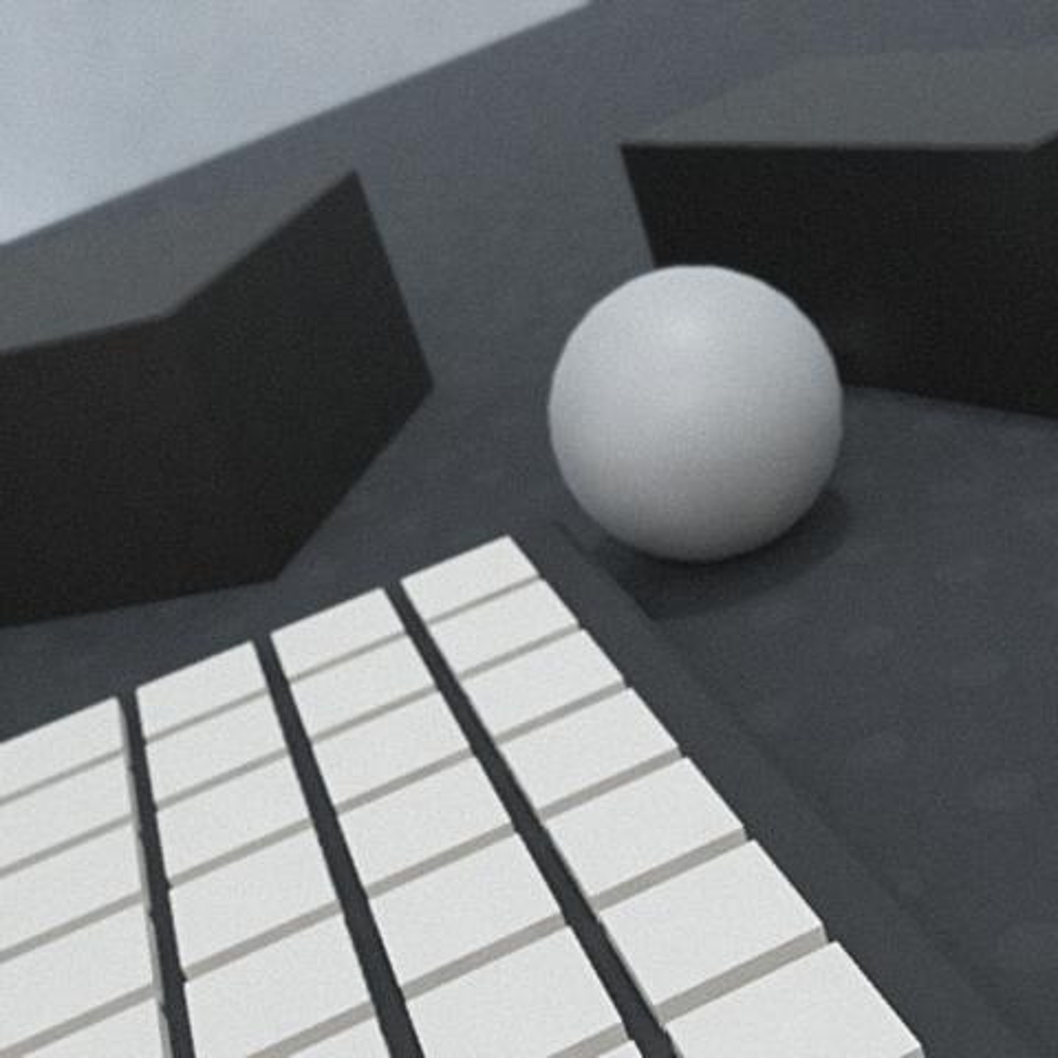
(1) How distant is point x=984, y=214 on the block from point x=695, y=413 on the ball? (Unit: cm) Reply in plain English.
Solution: I'd say 6 centimeters.
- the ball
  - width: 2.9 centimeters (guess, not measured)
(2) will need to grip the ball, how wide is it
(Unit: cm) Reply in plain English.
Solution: It's about 4.1 centimeters across.
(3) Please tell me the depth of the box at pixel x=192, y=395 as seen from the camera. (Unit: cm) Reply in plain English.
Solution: About 29.7 centimeters from the camera.
